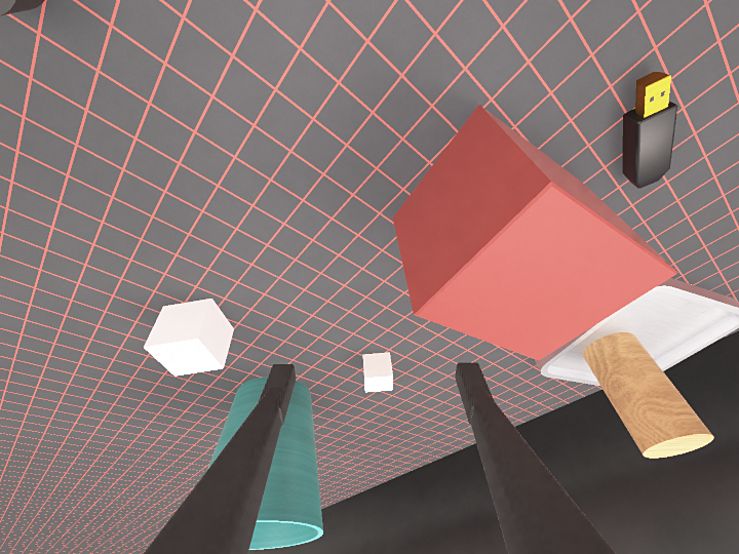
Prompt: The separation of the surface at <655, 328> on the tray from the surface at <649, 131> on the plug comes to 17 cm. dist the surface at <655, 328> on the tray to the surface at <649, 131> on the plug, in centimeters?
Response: 17 cm

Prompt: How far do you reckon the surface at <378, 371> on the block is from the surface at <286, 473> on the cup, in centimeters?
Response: ~8.1 cm

